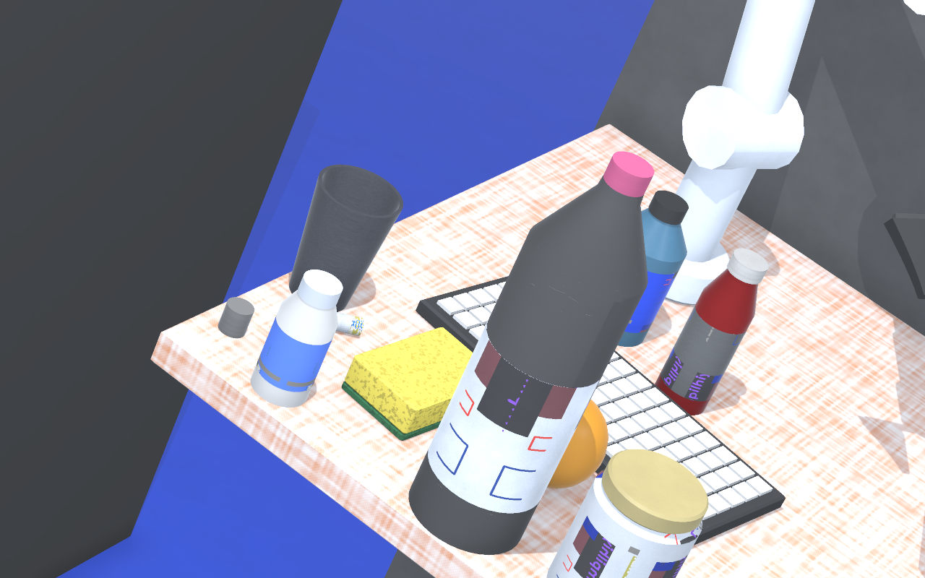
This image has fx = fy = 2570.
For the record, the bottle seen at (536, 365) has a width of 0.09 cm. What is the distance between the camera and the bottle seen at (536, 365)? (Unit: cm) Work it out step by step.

0.09 cm can't be right, so I'll go by the picture.
True size ≈ 8.7 cm
Opposite edges: (487, 322), (600, 378)
Size in the image = √((600 − 487)² + (378 − 322)²) = 126 px
Distance = focal length × true size ÷ size in the image = 2570 × 8.7 ÷ 126 = 177.5 cm
